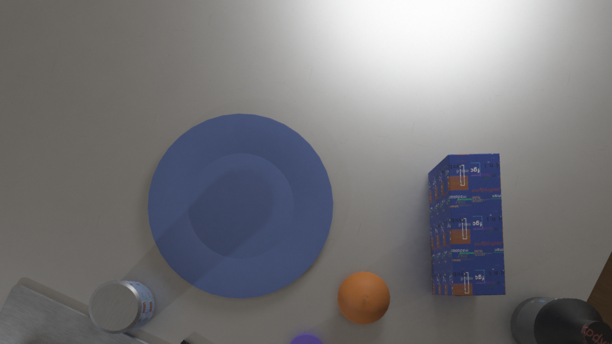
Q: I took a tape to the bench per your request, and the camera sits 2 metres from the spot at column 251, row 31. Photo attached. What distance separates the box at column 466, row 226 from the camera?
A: about 1.68 metres
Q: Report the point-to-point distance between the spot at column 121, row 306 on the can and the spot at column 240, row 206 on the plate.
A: about 0.3 metres
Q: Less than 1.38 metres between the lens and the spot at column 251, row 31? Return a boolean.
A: false
